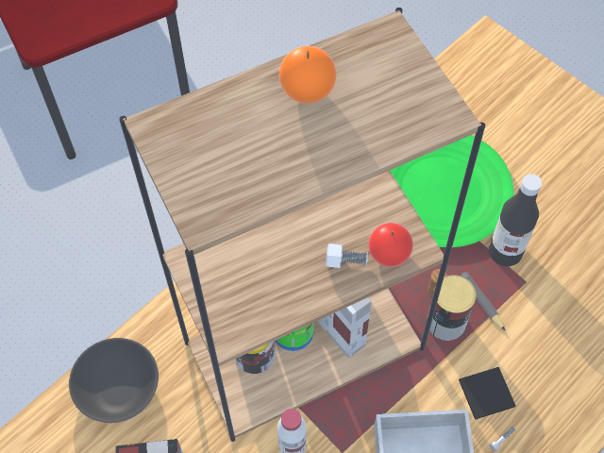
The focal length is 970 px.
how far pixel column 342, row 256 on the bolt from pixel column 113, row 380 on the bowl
roughly 50.7 centimeters

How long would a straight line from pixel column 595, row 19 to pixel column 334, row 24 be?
roughly 84 centimeters

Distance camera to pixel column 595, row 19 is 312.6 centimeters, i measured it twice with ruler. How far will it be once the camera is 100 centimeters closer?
212.6 centimeters

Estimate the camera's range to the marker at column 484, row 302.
roughly 164.4 centimeters

